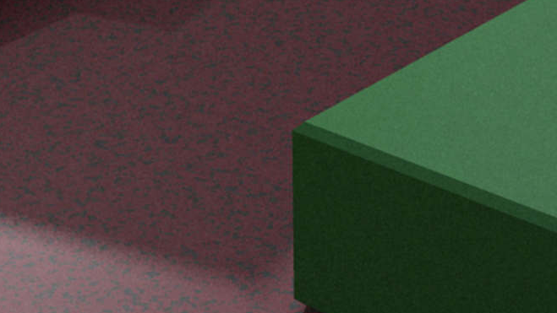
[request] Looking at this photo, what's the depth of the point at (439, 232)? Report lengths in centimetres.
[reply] 42
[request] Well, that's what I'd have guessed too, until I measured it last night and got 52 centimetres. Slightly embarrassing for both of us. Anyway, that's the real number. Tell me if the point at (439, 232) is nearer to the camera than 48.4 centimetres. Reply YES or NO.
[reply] NO
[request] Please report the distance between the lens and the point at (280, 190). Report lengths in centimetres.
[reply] 62.8
